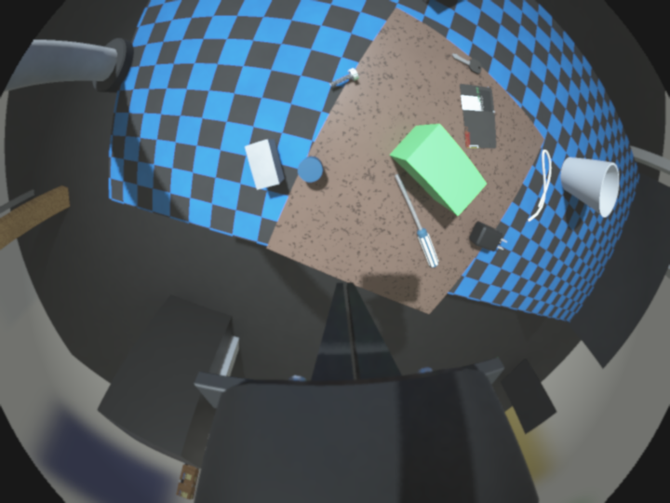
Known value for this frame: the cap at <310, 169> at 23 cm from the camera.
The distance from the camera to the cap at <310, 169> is 23 cm.
